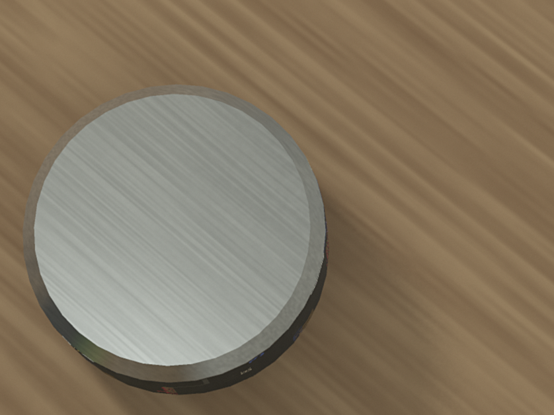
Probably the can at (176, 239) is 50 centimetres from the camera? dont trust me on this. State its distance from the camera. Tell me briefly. It's about 53.5 centimetres away.
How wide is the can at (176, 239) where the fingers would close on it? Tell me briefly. The can at (176, 239): about 8.7 centimetres.
